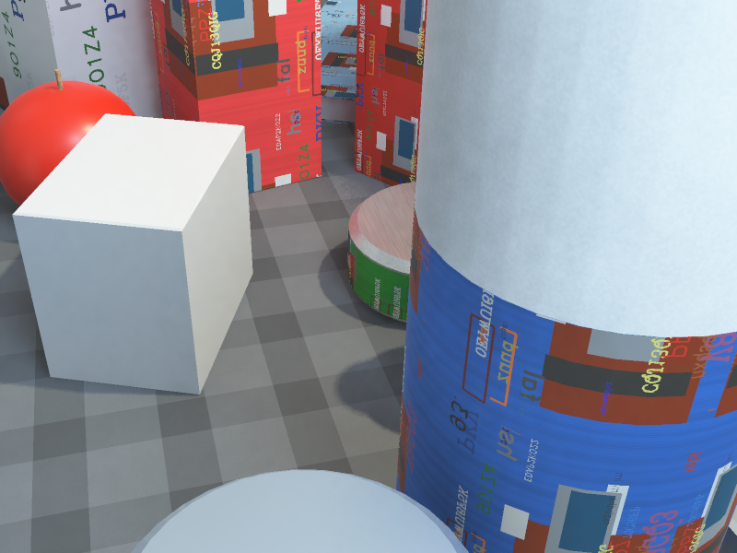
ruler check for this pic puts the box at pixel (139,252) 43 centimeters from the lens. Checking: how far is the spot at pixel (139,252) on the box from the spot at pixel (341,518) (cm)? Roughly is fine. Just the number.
23
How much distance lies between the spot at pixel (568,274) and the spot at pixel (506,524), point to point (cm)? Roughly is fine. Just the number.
9
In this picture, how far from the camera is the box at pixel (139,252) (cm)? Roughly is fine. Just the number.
43
